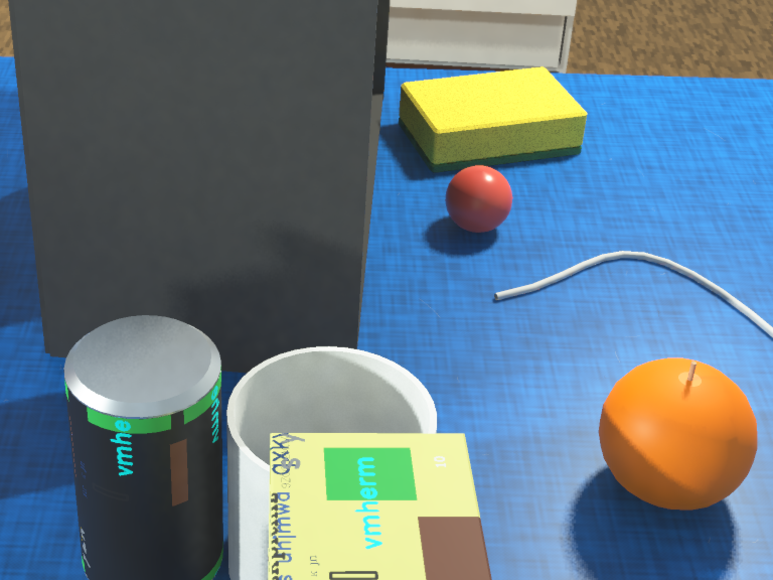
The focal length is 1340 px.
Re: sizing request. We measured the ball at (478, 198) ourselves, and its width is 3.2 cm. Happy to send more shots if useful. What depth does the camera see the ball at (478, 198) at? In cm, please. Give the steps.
Physical size ≈ 3.2 cm, as given
Opposite edges: (445, 198), (511, 198)
Size in the image = 511 - 445 = 66 px
Distance from the camera = focal length * physical size / size in the image = 1340 * 3.2 / 66 = 65.0 cm
